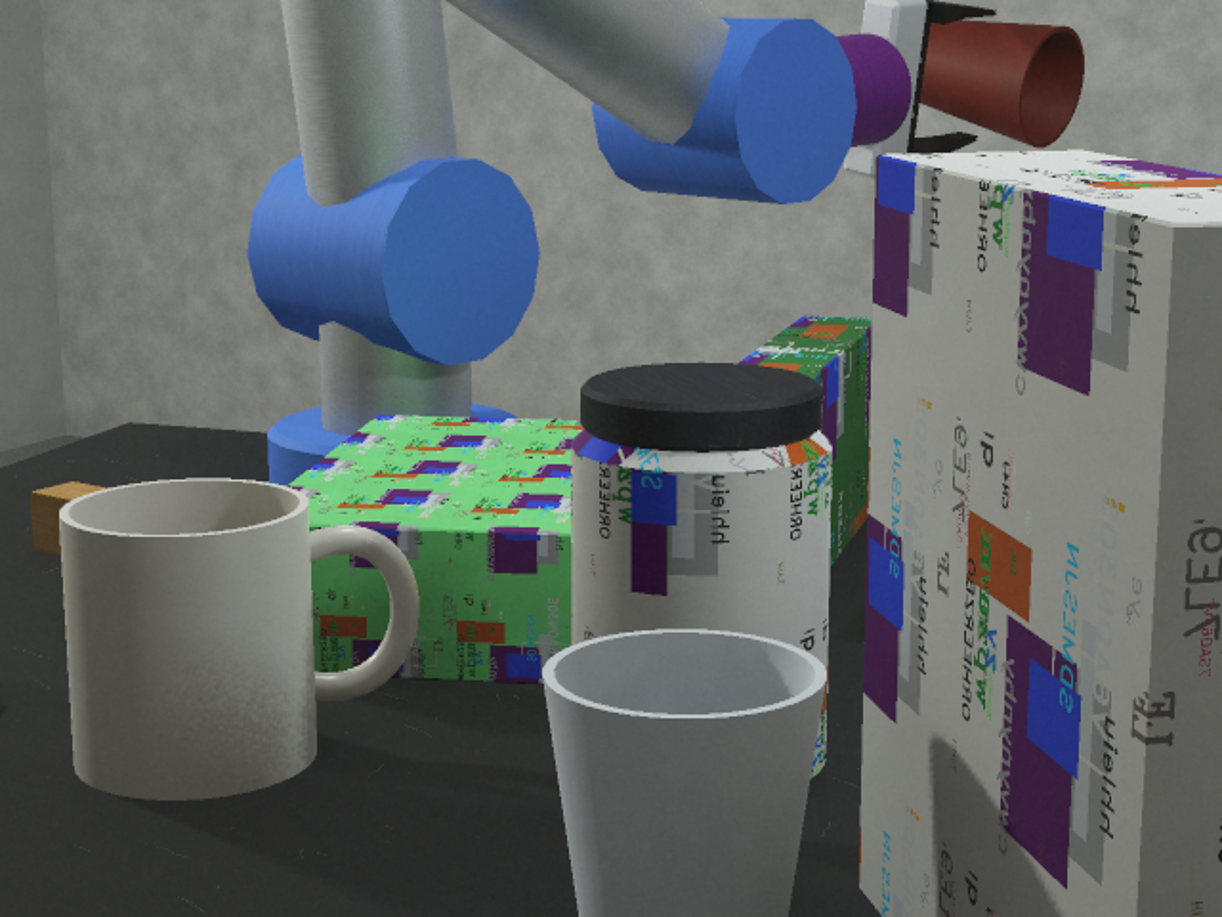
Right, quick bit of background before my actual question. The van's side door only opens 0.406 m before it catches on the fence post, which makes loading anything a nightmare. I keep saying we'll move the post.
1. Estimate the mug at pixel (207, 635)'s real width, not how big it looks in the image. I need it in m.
0.116 m
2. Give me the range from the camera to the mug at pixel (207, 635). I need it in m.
0.683 m
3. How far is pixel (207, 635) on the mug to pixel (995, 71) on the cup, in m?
0.836 m
